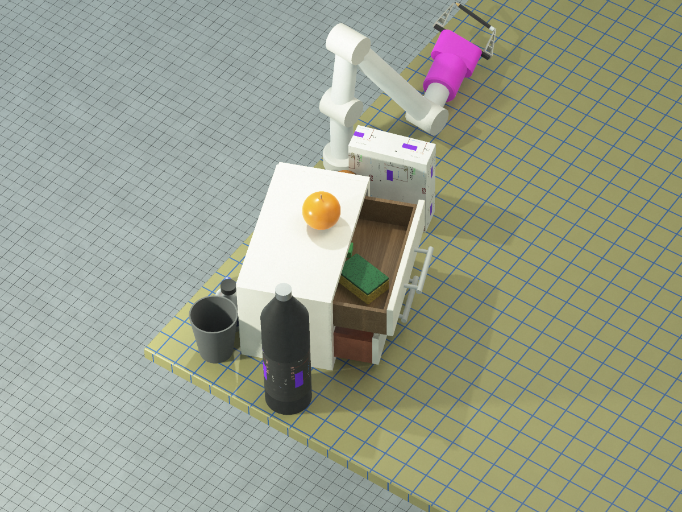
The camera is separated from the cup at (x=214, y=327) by 5 m.
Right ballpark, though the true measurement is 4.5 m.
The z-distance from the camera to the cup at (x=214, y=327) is 4.5 m.
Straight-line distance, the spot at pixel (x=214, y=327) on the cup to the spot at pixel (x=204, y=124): 1.42 m.
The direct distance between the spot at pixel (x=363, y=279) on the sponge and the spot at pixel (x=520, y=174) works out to 0.47 m.
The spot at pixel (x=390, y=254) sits 4.51 m from the camera.
